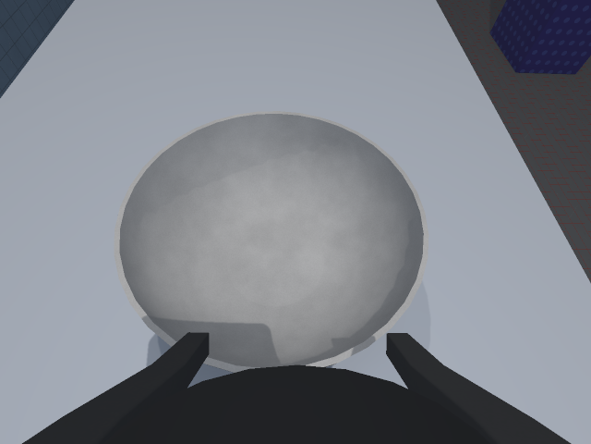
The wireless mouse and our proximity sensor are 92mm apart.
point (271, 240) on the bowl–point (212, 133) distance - 93mm
